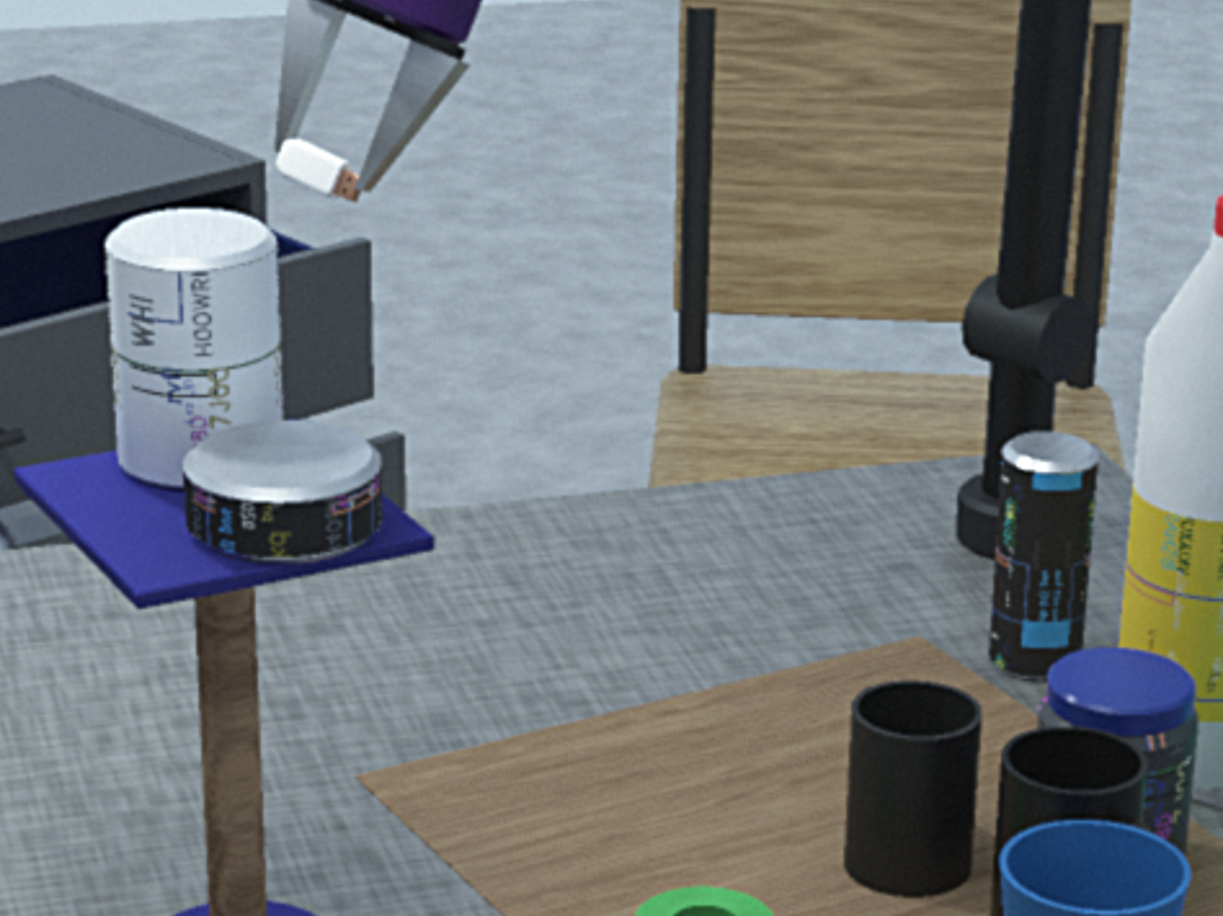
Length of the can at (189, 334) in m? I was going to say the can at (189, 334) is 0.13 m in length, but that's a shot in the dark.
0.1
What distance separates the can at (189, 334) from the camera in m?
1.49
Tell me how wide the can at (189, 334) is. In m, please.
0.07
